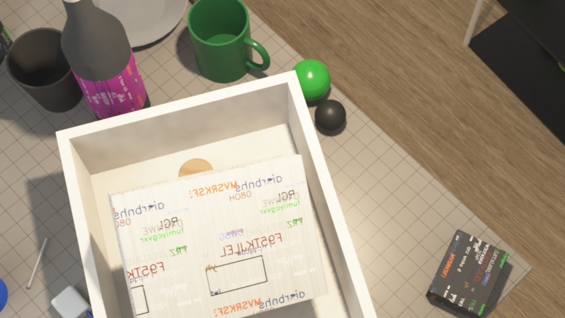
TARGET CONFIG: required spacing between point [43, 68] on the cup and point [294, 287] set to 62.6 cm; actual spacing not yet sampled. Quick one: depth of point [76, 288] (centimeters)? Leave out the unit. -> 109.5
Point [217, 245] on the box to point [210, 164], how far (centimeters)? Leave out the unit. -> 20.1
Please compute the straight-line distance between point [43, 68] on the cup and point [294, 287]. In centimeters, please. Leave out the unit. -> 49
